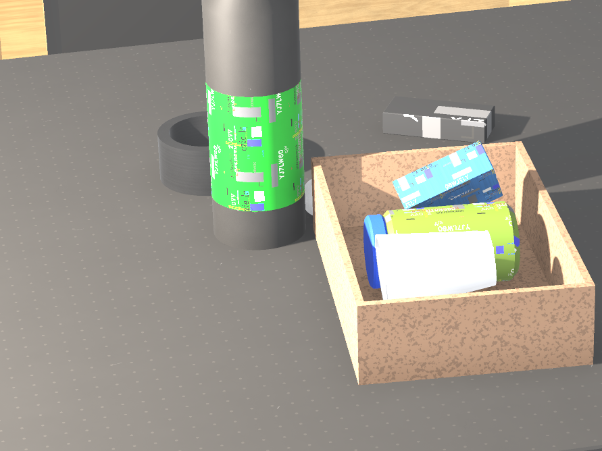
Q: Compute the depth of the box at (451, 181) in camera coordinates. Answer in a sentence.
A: Along the camera's viewing axis, the box at (451, 181) is 2.11 metres out.
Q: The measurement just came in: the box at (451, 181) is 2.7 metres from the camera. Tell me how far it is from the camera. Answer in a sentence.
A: The box at (451, 181) sits 2.7 metres from the camera.
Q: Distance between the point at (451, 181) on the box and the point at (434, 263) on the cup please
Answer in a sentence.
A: In the real scene, the point at (451, 181) on the box and the point at (434, 263) on the cup are separated by 0.15 metres, point to point.
